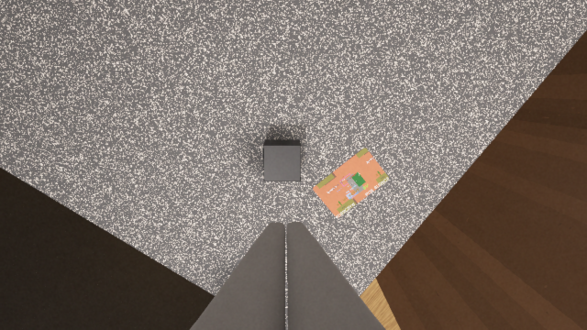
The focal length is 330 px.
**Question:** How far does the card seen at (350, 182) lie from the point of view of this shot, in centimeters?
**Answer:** 43.2 cm

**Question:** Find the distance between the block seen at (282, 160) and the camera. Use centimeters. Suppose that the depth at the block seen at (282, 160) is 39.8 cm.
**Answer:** 39.8 cm

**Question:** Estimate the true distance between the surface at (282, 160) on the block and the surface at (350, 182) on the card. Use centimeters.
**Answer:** 11 cm

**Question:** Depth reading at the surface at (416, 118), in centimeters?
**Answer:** 43.6 cm

